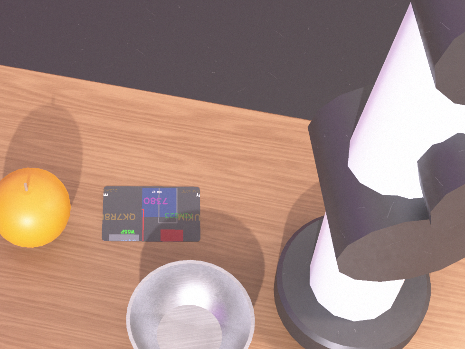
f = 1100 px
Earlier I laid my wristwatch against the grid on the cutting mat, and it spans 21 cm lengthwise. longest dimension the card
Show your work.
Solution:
Distance ≈ 96.7 cm
Edges: (102, 213), (199, 214)
Span in pixels = √((199 - 102)² + (214 - 213)²) = 97 px
Physical span = distance · span in pixels / focal length = 96.7 · 97 / 1100 = 8.5 cm
